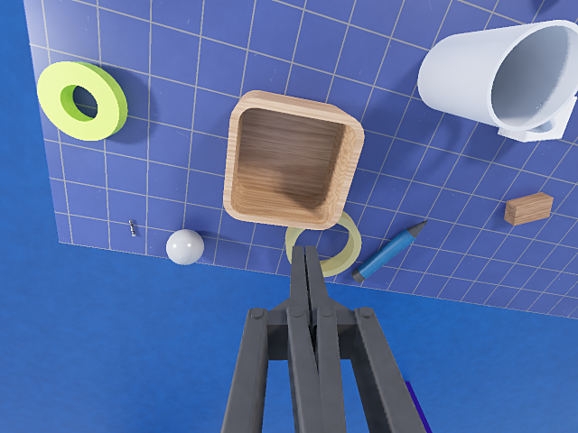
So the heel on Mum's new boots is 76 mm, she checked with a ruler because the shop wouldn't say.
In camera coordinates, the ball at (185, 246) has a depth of 321 mm.
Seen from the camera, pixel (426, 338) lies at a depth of 1603 mm.
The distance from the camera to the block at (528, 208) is 356 mm.
